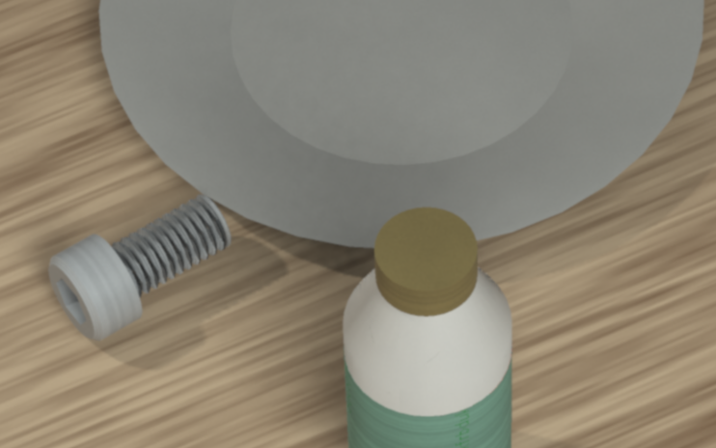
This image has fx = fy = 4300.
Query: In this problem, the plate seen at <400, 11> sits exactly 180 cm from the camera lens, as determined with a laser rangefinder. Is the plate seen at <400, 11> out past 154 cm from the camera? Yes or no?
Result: yes
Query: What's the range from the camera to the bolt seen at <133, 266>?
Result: 170 cm
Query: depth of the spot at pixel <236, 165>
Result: 174 cm
